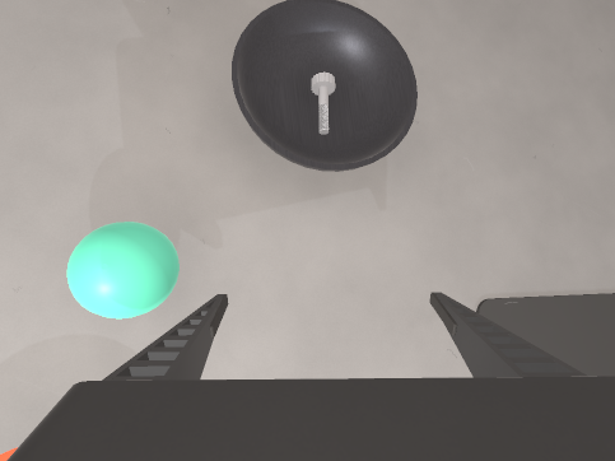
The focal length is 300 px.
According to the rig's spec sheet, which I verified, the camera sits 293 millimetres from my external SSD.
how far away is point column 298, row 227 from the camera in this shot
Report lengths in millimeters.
That's 172 millimetres.
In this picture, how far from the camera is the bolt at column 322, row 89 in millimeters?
It's roughly 174 millimetres from the lens.
